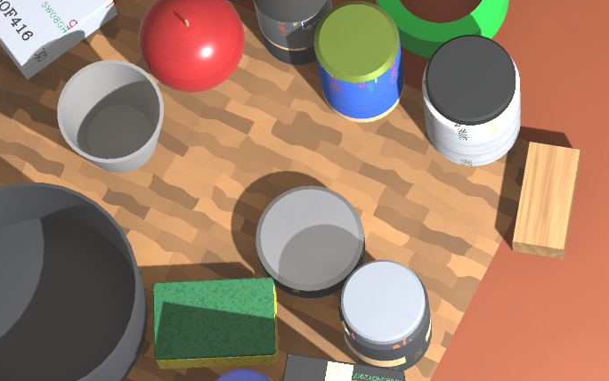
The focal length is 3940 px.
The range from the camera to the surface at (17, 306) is 312 cm.
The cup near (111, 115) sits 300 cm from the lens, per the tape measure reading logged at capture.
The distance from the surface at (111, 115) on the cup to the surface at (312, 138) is 15 cm.
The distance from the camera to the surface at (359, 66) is 288 cm.
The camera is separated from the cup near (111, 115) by 300 cm.
